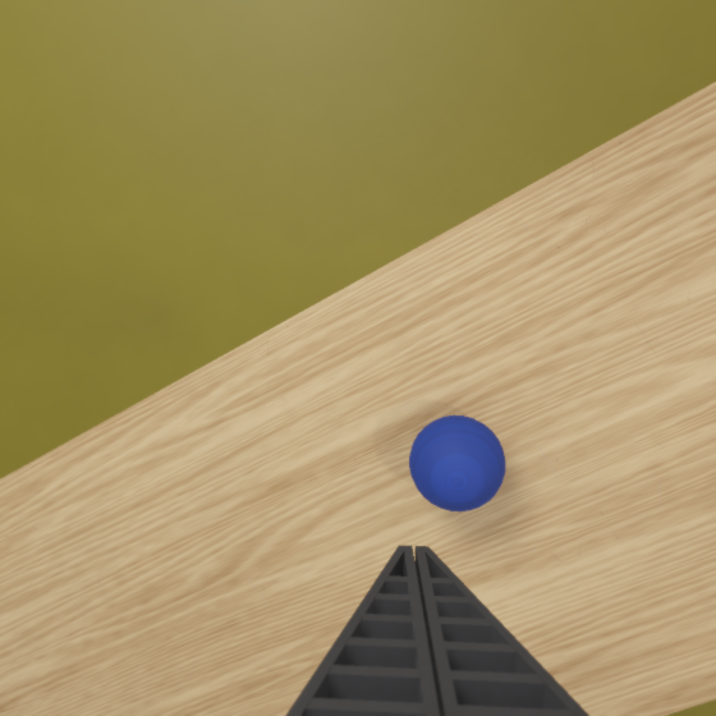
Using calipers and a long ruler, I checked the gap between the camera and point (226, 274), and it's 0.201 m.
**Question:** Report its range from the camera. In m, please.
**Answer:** 0.201

